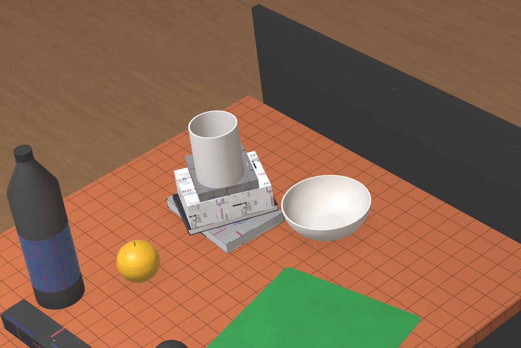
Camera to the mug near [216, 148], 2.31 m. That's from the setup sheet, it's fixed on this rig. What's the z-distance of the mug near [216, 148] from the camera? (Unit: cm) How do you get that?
Distance ≈ 231.0 cm (as stated)
So the depth is 231.0 cm.
